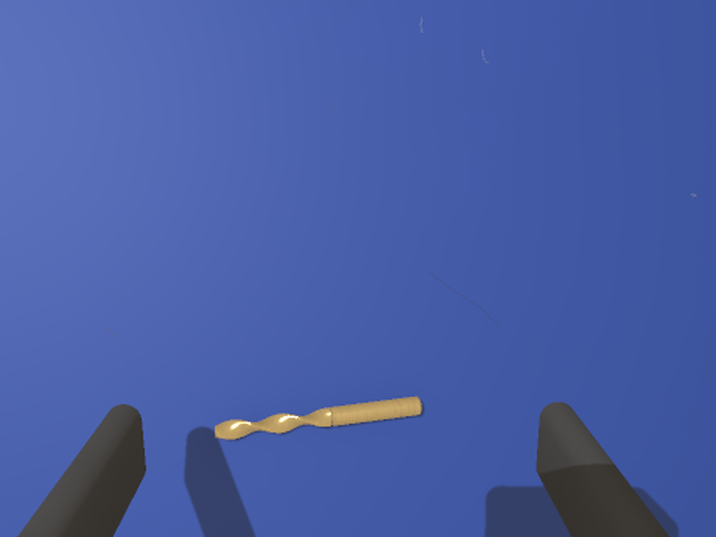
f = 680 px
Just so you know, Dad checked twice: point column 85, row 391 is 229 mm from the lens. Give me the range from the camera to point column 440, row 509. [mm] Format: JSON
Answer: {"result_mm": 253}
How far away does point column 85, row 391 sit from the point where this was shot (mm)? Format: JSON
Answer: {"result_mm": 229}
